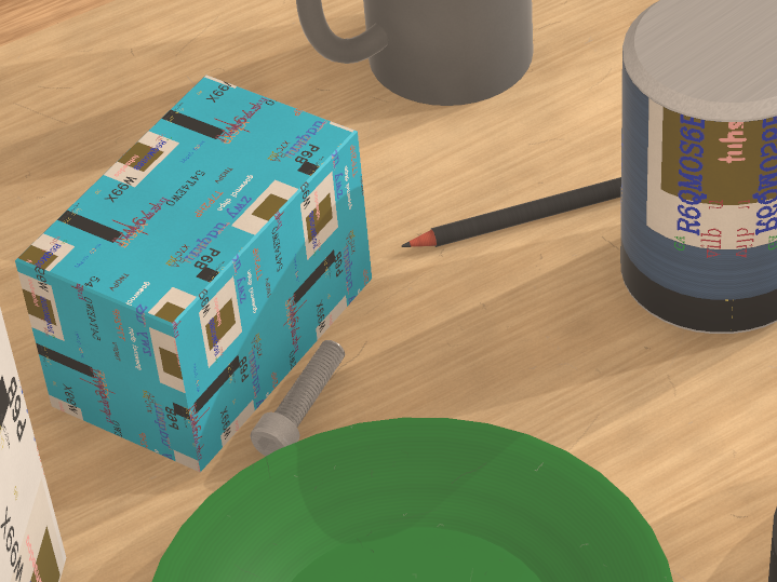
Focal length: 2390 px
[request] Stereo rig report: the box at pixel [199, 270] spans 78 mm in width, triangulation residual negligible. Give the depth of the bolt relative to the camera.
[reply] Depth: 678 mm.
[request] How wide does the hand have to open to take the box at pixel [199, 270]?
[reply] It's 78 mm, as stated.
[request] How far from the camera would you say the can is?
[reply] It's 650 mm away.
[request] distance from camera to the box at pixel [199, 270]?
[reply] Depth: 642 mm.
